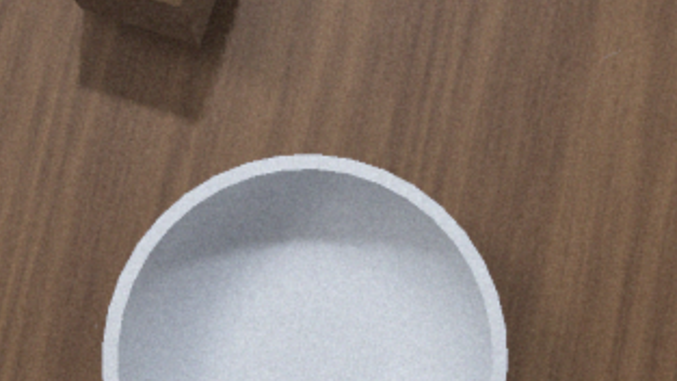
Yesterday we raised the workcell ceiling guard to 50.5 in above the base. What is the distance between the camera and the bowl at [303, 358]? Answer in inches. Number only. 7.9
